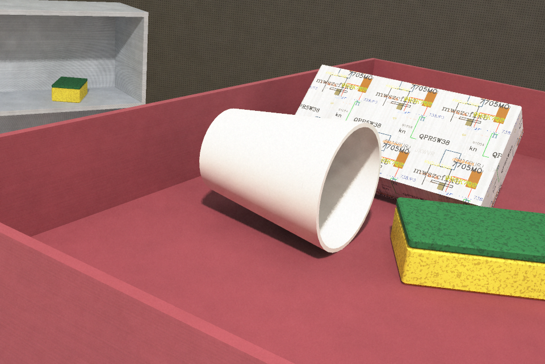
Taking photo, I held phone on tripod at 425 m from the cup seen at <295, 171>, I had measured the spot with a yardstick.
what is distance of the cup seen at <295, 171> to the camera 425 m can't be right. It looks like about 425mm.
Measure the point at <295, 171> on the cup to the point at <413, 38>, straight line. 2893mm.
